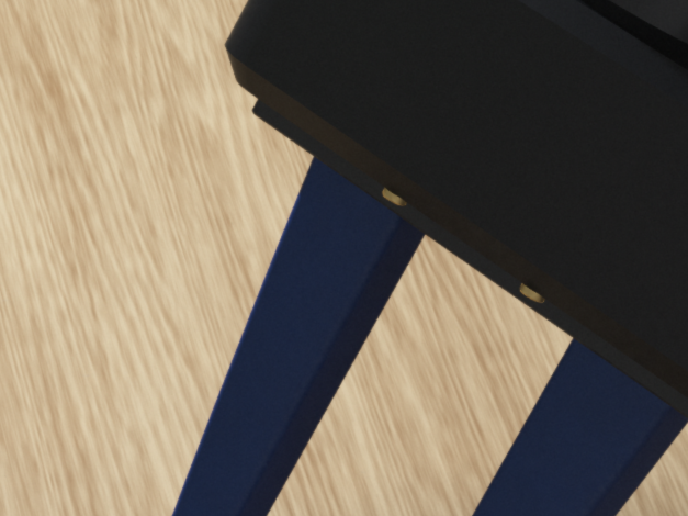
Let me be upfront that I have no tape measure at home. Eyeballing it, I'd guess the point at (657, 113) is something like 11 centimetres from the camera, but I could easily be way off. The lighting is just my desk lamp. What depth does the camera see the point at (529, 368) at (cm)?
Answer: 193.9
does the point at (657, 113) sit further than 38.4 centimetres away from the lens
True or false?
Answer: True
